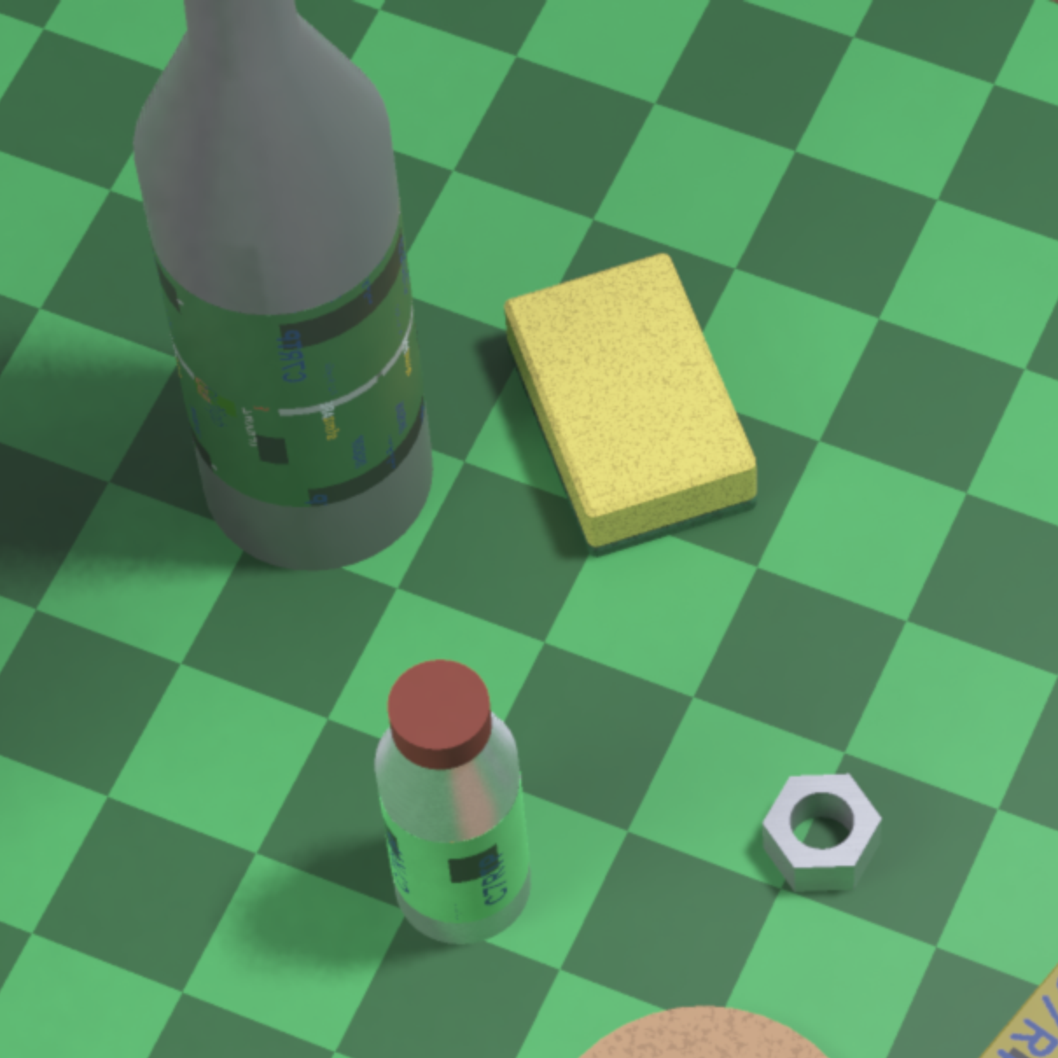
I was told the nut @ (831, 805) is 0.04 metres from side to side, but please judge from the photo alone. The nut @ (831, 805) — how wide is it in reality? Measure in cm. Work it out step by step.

Distance from the camera ≈ 146.7 cm
Edges: (763, 833), (880, 833)
Apparent span = 880 - 763 = 117 px
Focal length ≈ 4720 px
True span = distance from the camera * apparent span / focal length = 146.7 * 117 / 4720 = 3.6 cm
